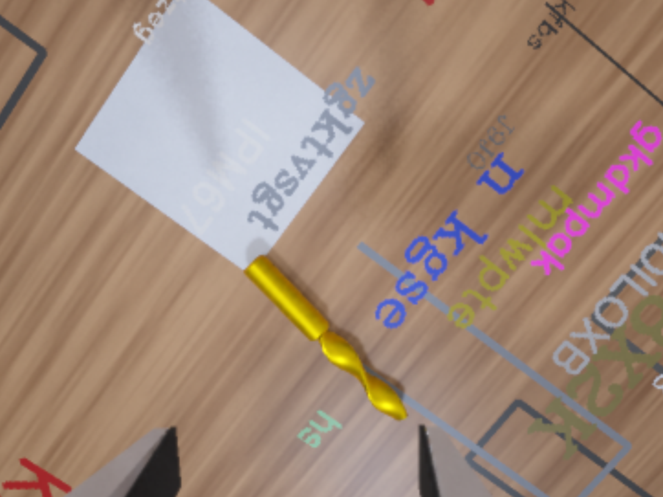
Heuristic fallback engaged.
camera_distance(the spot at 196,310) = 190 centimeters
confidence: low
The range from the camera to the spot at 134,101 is 19.3 centimeters.
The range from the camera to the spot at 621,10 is 17.8 centimeters.
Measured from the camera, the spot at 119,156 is 19.7 centimeters away.
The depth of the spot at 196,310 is 20.8 centimeters.
